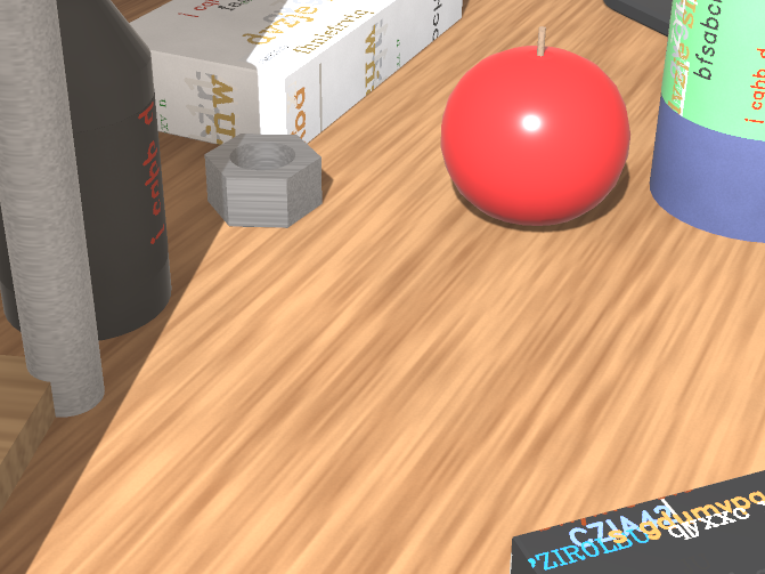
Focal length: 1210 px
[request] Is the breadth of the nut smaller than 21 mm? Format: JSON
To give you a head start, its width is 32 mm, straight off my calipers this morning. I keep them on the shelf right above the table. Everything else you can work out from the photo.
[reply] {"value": false}
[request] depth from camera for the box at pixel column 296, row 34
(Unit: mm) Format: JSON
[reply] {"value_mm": 390}
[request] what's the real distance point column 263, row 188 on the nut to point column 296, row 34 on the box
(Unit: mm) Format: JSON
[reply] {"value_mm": 79}
